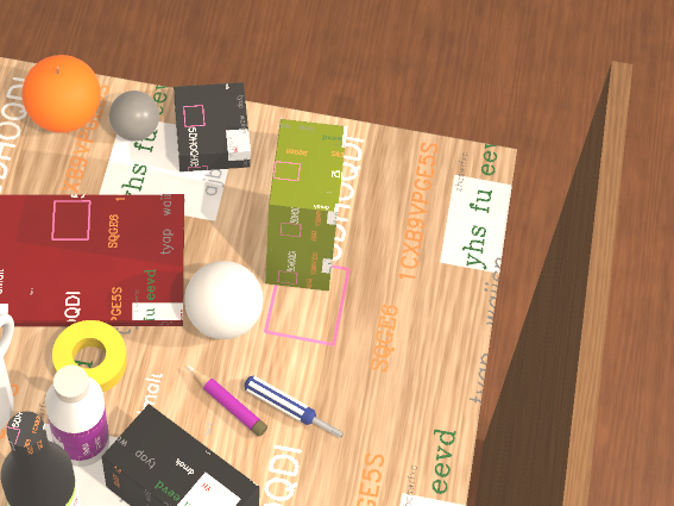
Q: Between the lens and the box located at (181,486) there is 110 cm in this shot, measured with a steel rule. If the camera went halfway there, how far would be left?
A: 55 cm.
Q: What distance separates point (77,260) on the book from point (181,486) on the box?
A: 21 cm.
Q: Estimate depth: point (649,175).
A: 200 cm.
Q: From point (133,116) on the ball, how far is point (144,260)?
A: 11 cm.
